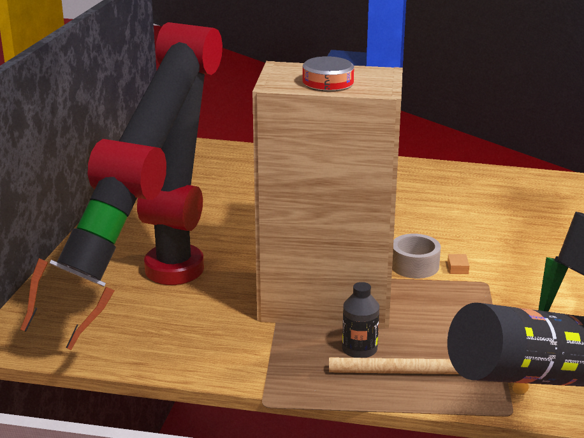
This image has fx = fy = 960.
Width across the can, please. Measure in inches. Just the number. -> 3.3
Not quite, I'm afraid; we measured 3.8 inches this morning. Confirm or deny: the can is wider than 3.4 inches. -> Yes.
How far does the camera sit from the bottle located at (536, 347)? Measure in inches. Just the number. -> 50
